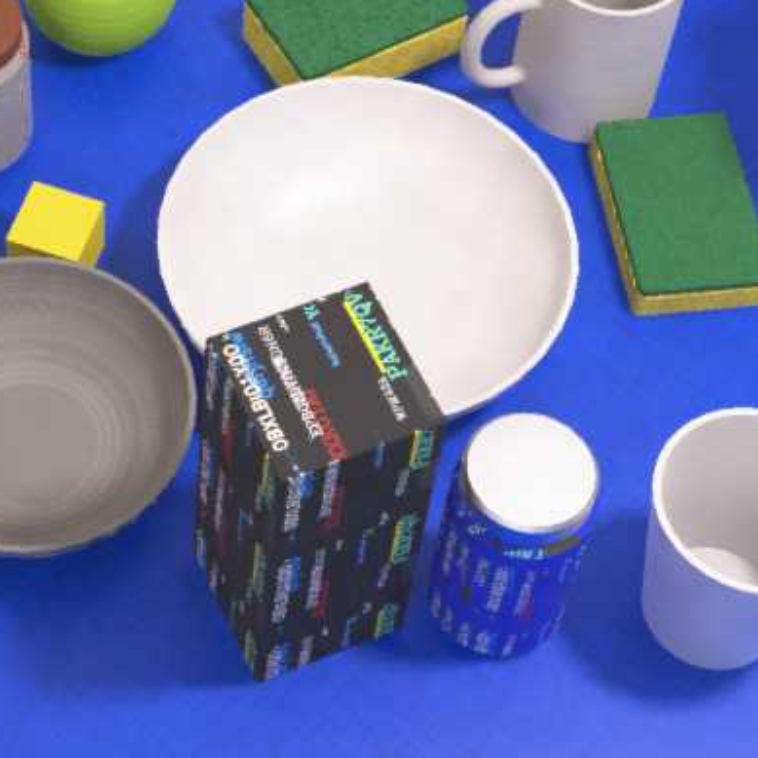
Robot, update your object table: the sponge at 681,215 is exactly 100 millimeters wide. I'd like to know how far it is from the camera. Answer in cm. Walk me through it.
True size: about 10.0 cm (from the question)
Edges: (610, 232), (749, 195)
Size in the image = sqrt((749 - 610)^2 + (232 - 195)^2) = 144 px
Focal length: about 2420 px
Distance from the camera = focal length * true size / size in the image = 2420 * 10.0 / 144 = 168.1 cm
